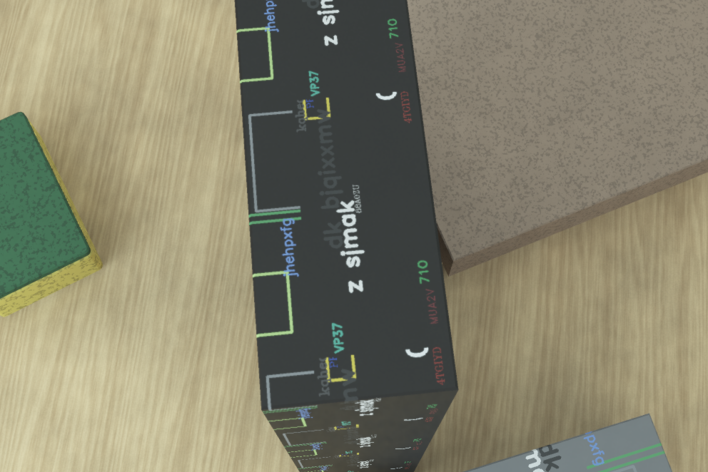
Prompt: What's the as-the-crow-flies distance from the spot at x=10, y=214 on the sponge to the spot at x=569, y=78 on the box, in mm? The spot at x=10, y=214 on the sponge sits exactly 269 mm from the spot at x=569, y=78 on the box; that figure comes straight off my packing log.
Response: 269

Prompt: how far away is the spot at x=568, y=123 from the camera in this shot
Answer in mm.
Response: 461

